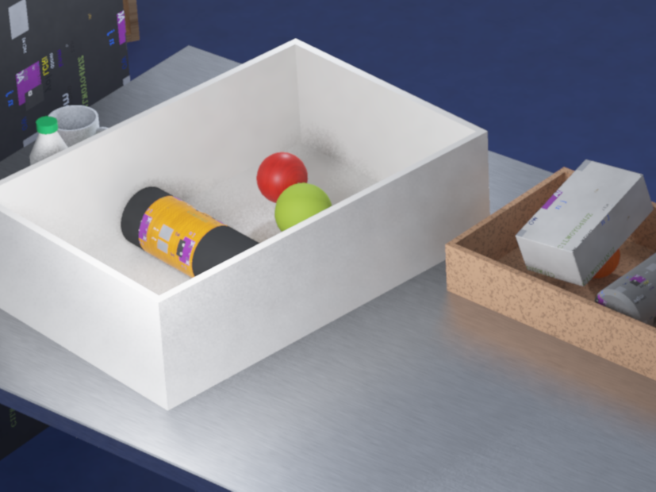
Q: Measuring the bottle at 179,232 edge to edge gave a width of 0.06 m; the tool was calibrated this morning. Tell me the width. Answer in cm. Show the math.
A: Real size = 6.0 cm (from the question)
Answer: 6.0 cm
